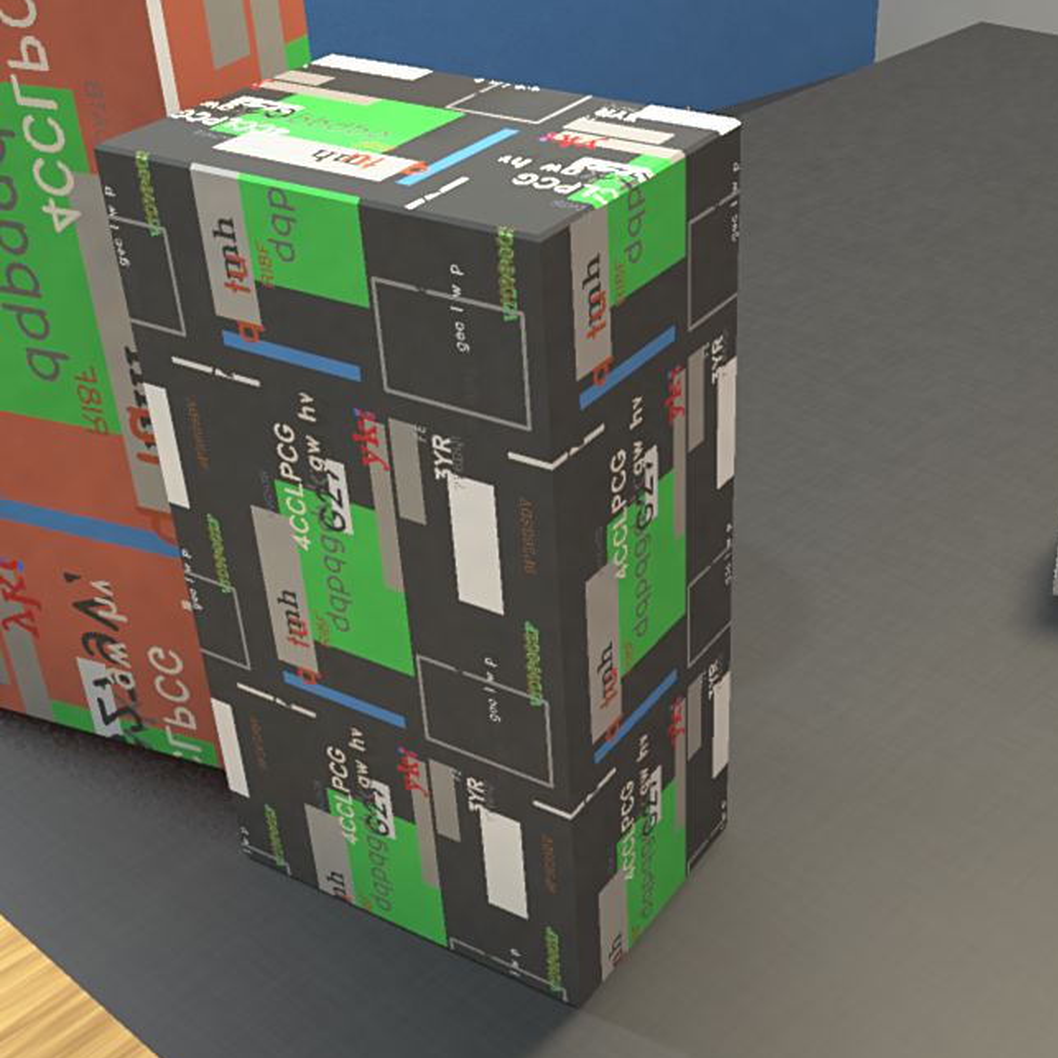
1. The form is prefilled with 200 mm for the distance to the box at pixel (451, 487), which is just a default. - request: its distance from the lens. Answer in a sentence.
The depth at the box at pixel (451, 487) is 272 mm.
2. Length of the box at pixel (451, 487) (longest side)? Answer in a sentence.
The overall length of the box at pixel (451, 487) works out to 181 mm.
